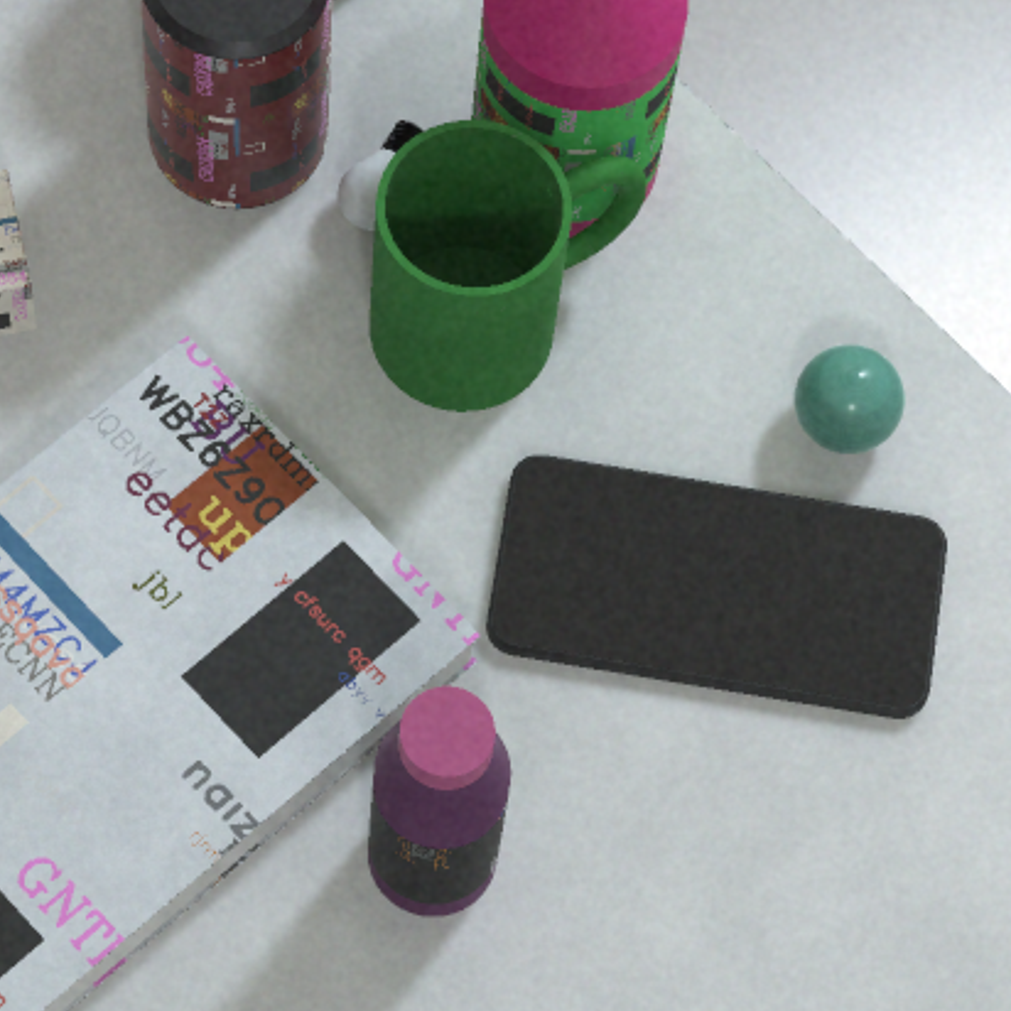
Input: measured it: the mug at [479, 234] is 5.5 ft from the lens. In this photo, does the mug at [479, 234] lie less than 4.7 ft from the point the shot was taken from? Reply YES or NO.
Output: NO.
